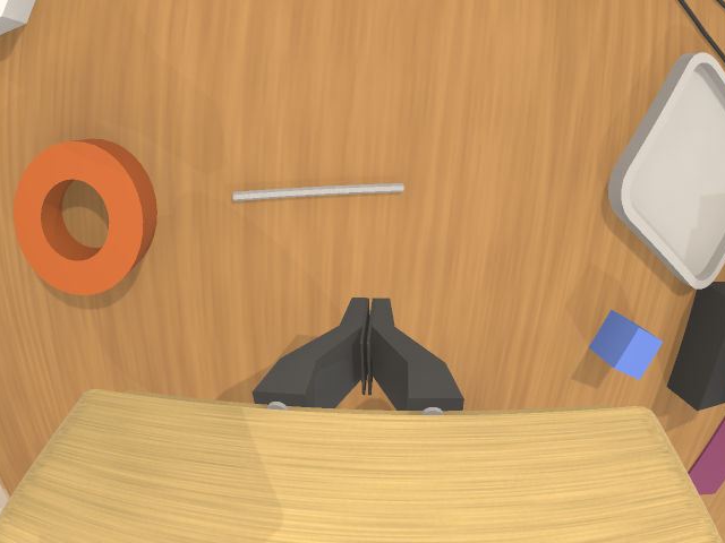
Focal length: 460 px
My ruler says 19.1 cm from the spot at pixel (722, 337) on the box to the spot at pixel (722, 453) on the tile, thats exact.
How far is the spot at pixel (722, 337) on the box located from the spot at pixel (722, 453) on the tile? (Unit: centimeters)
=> 19.1 cm, as you mentioned.
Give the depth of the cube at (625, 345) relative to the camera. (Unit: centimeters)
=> That's 20.4 cm.
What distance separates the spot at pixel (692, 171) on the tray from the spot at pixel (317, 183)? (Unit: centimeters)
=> Straight line: 20.1 cm.
